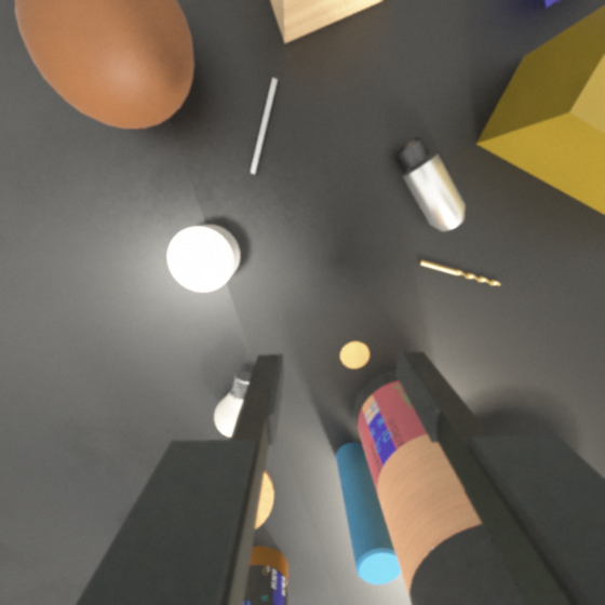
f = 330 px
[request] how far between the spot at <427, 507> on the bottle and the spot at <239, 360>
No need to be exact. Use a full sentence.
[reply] The distance from the spot at <427, 507> on the bottle to the spot at <239, 360> is 14 cm.
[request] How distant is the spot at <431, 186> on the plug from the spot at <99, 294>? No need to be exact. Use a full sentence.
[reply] From the spot at <431, 186> on the plug to the spot at <99, 294> it is 21 cm.
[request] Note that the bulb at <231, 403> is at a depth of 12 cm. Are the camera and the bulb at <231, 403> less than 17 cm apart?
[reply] Yes.
